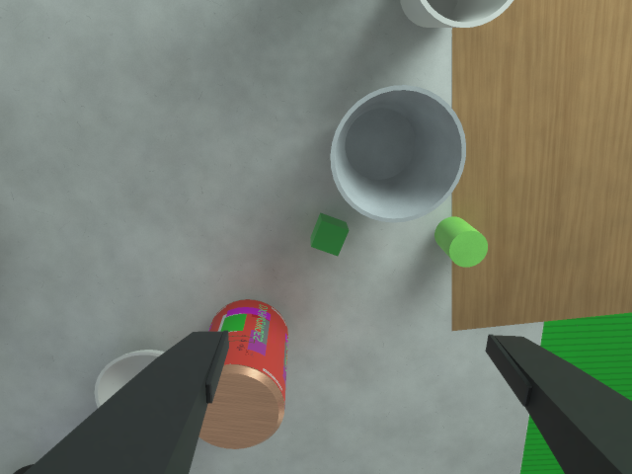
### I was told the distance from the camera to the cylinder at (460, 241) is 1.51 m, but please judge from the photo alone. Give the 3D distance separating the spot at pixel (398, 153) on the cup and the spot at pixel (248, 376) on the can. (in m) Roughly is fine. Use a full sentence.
The straight-line distance between the spot at pixel (398, 153) on the cup and the spot at pixel (248, 376) on the can is 0.21 m.

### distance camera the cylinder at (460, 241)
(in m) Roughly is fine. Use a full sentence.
The distance from the camera to the cylinder at (460, 241) is 0.35 m.

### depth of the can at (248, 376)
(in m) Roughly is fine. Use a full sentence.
Along the camera's viewing axis, the can at (248, 376) is 0.3 m out.

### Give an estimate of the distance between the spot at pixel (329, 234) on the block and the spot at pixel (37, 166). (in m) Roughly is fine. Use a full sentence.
In the real scene, the spot at pixel (329, 234) on the block and the spot at pixel (37, 166) are separated by 0.25 m, point to point.

